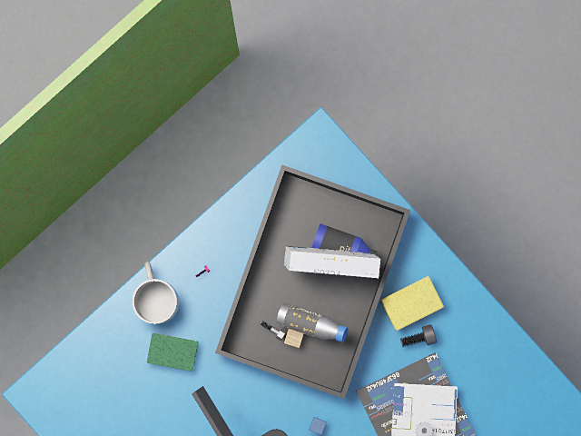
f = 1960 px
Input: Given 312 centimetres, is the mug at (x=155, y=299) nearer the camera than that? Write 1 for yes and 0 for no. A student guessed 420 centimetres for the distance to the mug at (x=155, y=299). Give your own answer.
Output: 0.
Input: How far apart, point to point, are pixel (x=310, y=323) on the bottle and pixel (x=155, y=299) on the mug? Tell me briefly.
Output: roughly 31 centimetres
